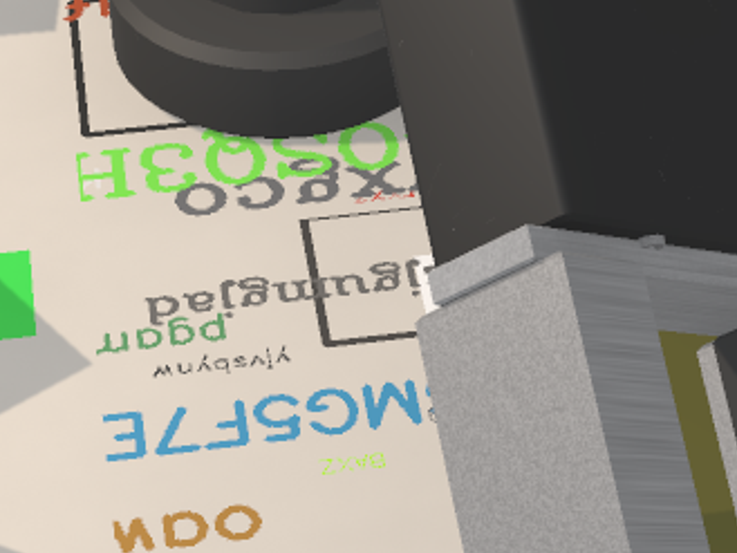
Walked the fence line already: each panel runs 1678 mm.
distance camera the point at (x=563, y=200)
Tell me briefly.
Roughly 461 mm from the viewpoint.

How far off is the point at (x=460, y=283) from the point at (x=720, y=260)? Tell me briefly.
It's about 51 mm.

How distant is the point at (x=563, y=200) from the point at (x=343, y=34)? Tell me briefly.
Close to 493 mm.

